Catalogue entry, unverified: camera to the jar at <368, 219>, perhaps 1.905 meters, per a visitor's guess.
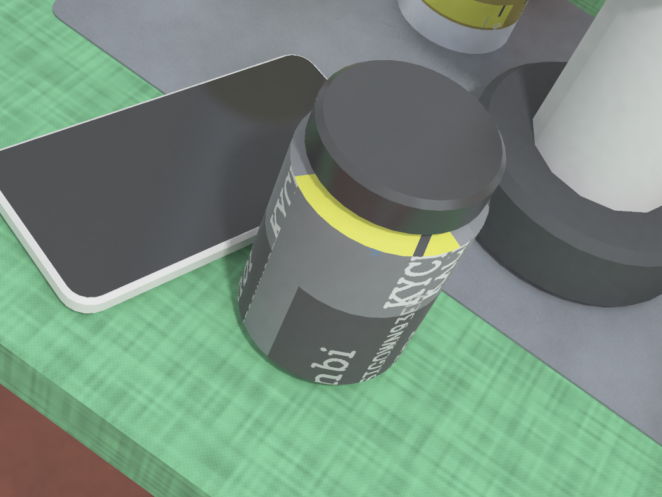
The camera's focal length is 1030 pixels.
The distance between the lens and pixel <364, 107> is 0.297 meters.
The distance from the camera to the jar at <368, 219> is 0.288 meters.
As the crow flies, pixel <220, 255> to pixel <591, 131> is 0.143 meters.
